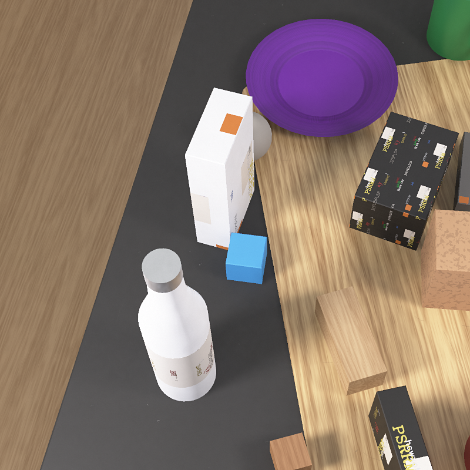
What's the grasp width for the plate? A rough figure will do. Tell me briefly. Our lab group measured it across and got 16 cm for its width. The stated value is 16 cm.
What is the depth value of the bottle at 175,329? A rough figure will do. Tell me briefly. Depth: 63 cm.
